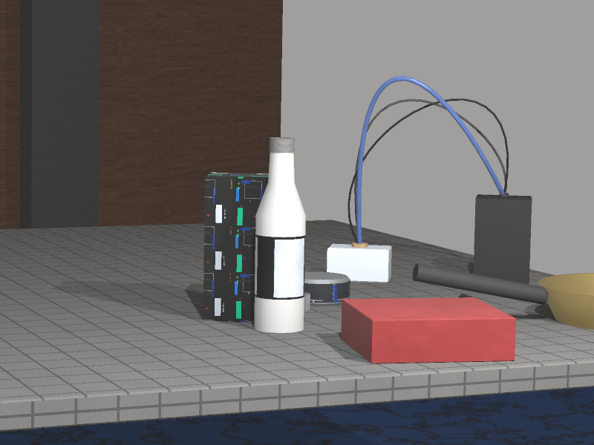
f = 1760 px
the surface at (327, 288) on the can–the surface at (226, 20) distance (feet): 14.9
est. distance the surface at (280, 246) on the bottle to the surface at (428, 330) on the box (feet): 0.8
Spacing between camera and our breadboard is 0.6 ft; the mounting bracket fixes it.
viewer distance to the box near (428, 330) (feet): 6.3
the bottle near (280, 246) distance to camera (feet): 6.8
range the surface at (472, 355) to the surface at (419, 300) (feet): 0.5
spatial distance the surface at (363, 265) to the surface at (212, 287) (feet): 1.4
